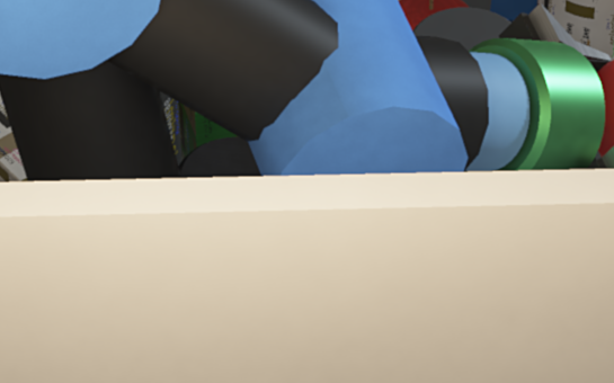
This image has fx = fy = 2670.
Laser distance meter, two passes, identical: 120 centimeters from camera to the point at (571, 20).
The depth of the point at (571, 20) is 120 centimeters.
